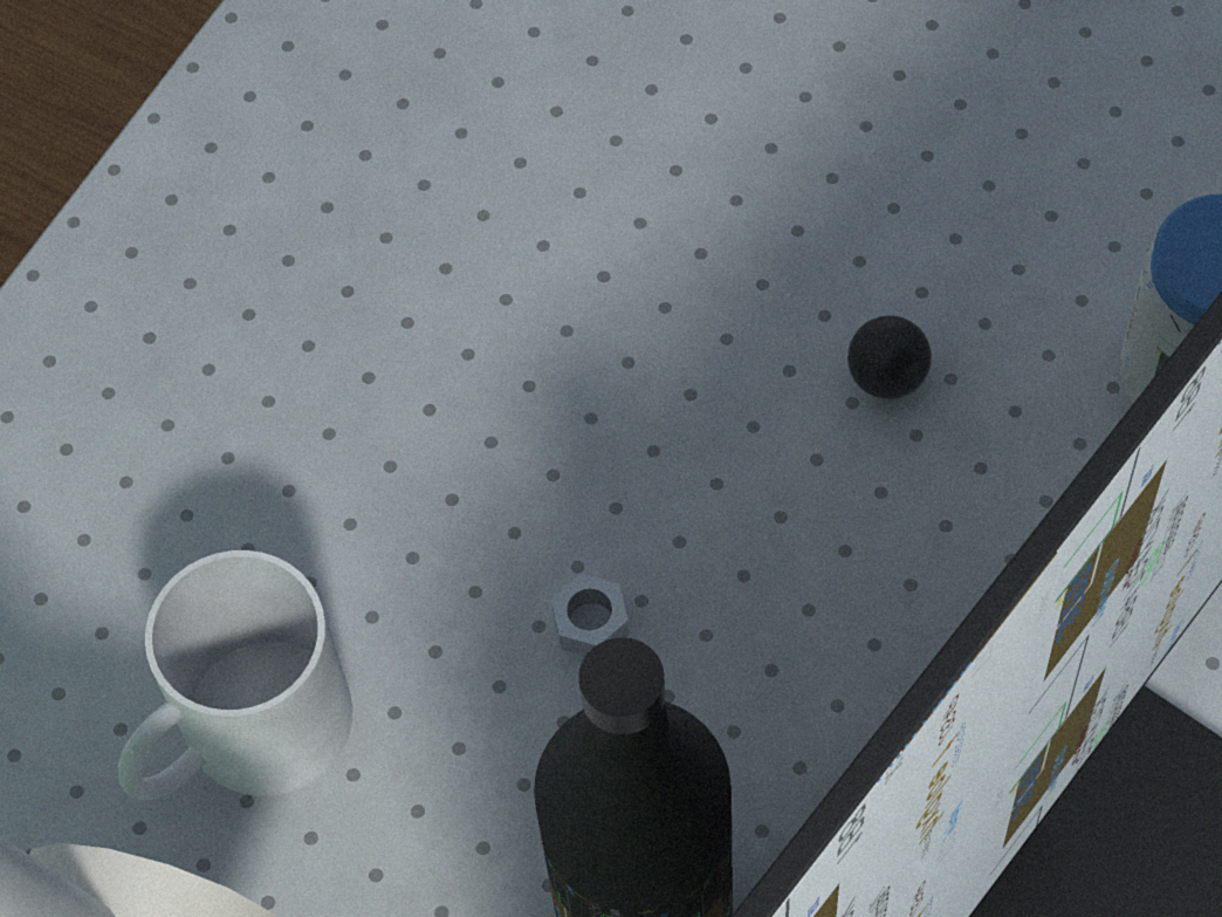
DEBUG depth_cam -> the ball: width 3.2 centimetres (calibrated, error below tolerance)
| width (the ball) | 3.2 centimetres |
